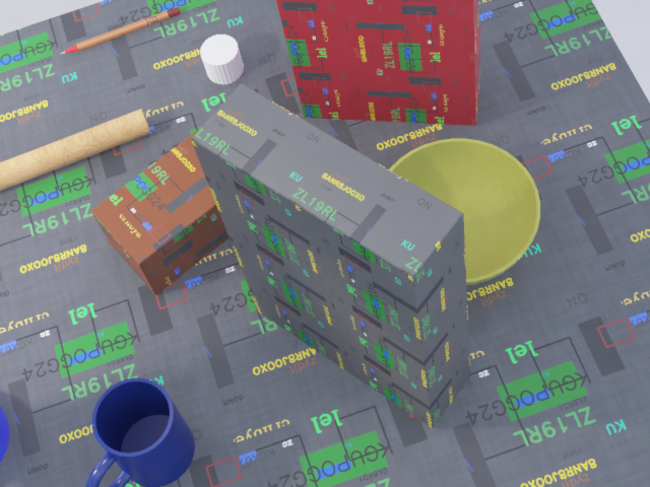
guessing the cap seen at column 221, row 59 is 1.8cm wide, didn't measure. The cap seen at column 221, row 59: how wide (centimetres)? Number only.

3.5

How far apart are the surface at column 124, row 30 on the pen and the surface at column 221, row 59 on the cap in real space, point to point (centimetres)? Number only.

12.7

